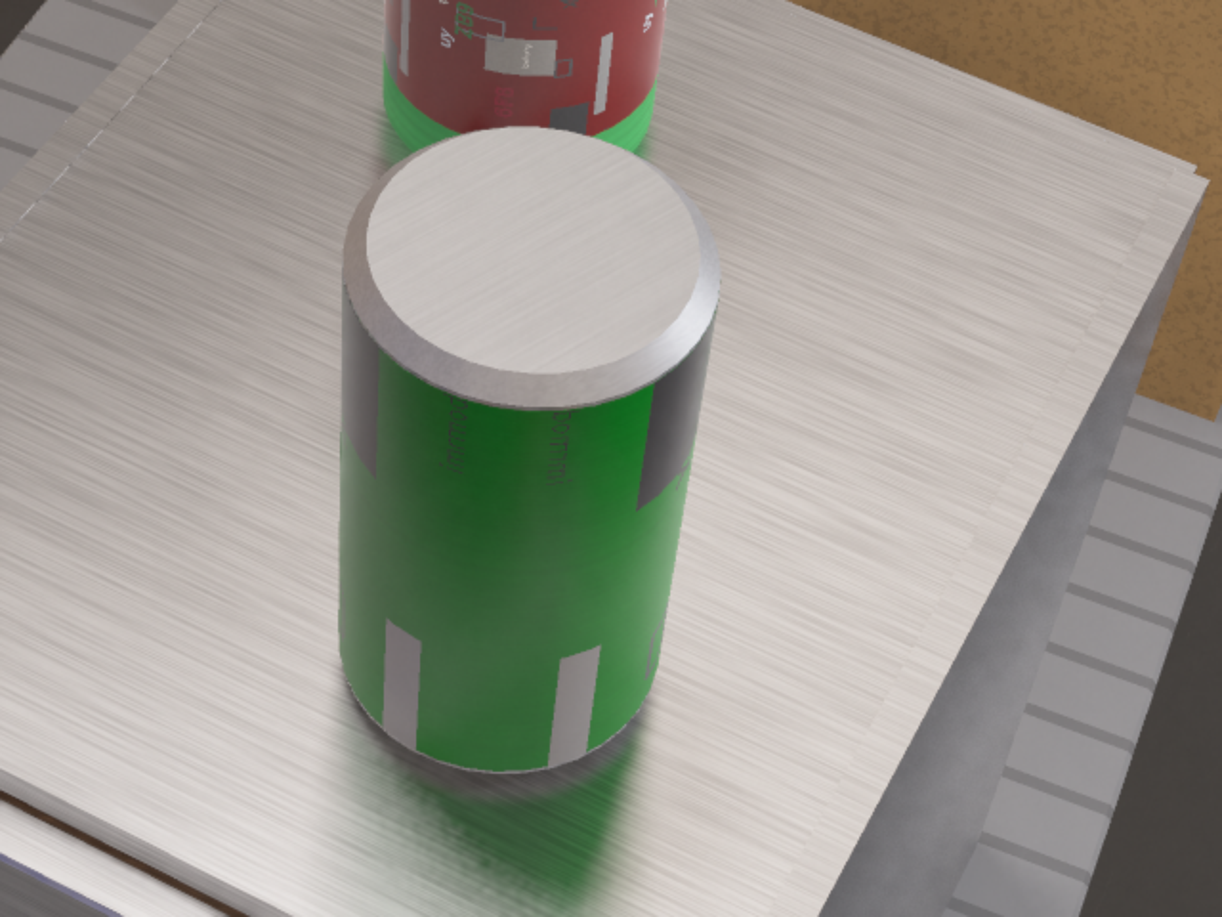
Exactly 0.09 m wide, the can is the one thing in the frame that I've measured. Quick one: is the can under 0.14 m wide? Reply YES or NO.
YES
